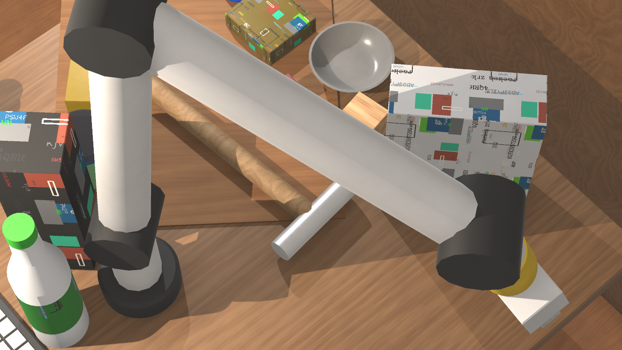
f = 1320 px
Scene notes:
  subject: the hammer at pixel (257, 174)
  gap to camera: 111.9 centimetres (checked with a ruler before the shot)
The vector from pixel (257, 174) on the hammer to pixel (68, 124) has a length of 20.1 centimetres.
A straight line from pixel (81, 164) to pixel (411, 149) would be 25.6 centimetres long.
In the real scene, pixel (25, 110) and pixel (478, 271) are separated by 52.7 centimetres, point to point.
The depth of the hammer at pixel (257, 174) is 111.9 centimetres.
